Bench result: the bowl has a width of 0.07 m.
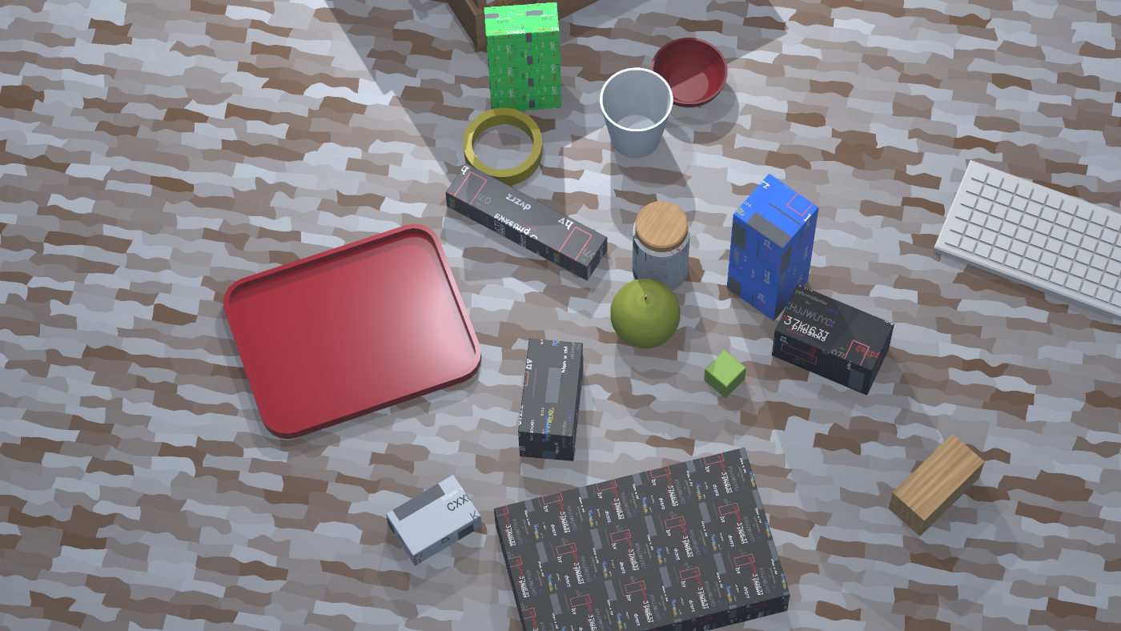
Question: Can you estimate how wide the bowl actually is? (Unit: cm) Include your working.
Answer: True size = 7.0 cm (your figure)
Answer: 7.0 cm
